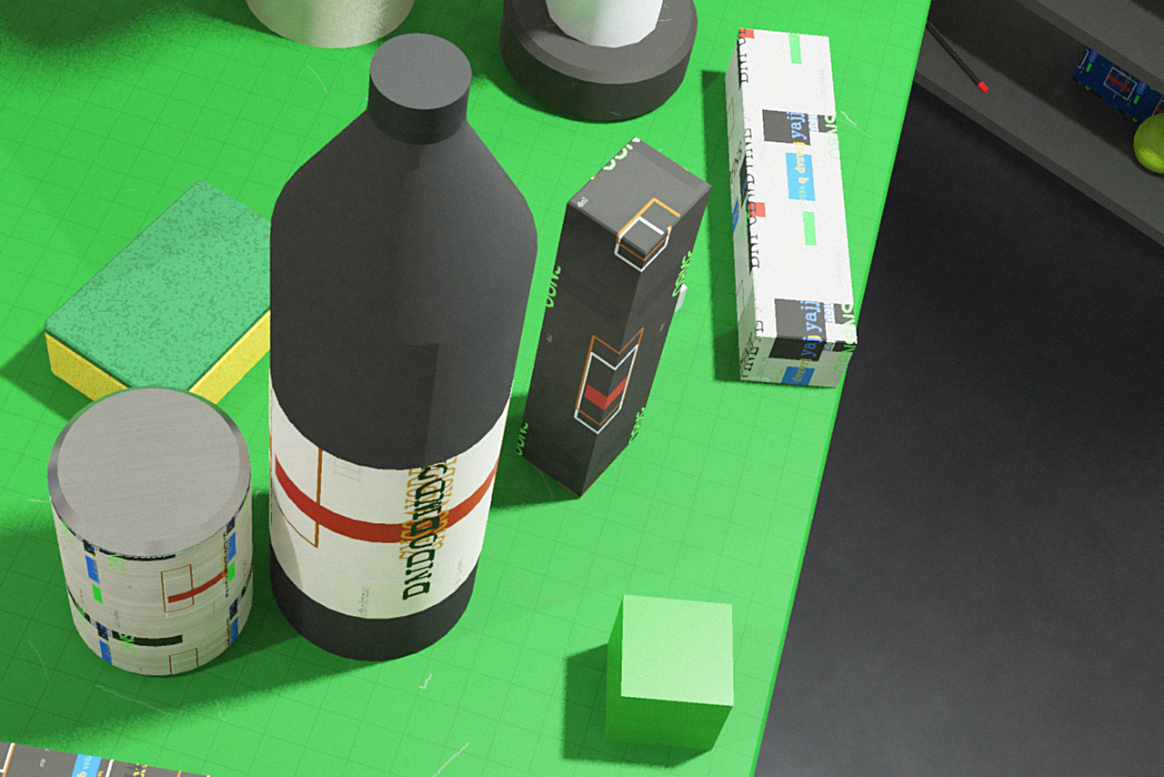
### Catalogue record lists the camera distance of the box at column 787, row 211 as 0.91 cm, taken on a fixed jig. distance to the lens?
It looks closer to 0.914 m, so I'd double-check that 0.91 cm.

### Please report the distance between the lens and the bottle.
Depth: 0.614 m.

